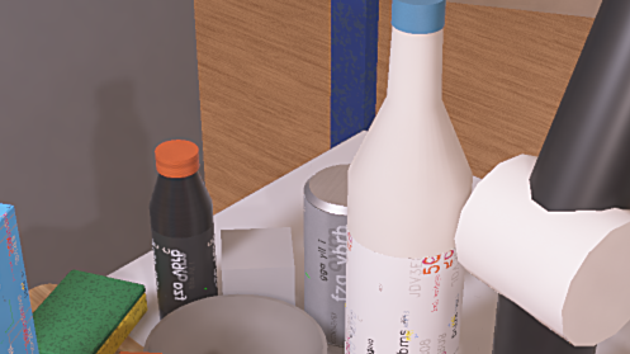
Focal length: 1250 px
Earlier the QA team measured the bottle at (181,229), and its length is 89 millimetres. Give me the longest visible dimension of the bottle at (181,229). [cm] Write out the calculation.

True size = 8.9 cm (from the question)
Answer: 8.9 cm
